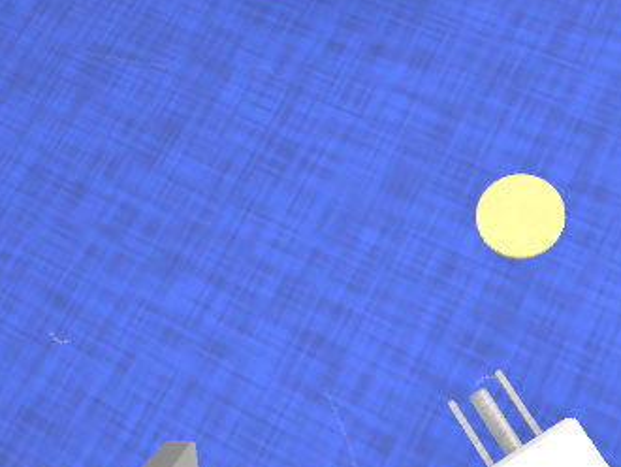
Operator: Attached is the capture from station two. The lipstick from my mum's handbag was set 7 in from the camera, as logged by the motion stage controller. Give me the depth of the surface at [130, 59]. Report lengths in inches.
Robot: 9.5 in.
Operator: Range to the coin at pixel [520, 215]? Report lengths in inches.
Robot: 7.4 in.
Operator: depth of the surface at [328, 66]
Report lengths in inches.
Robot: 8.7 in.
